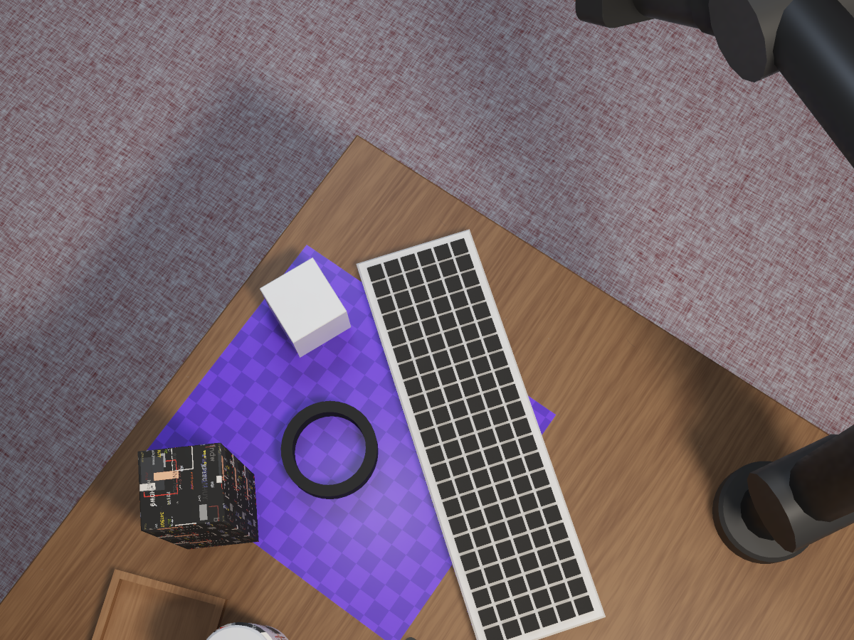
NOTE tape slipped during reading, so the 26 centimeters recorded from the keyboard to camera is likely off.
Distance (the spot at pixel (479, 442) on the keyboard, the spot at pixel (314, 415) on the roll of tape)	17.4 centimeters
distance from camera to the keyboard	122.4 centimeters
